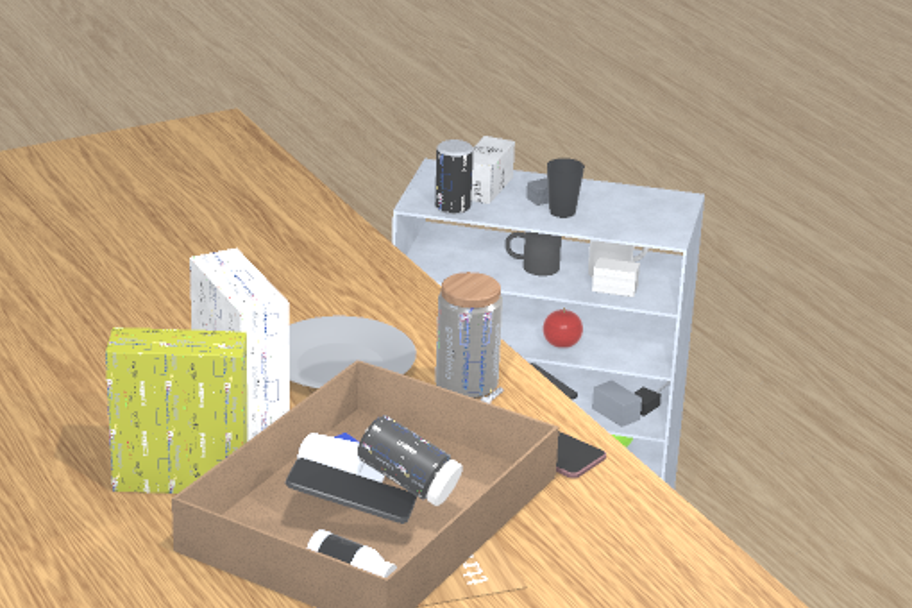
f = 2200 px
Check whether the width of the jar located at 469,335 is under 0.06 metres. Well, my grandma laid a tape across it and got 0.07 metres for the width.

no

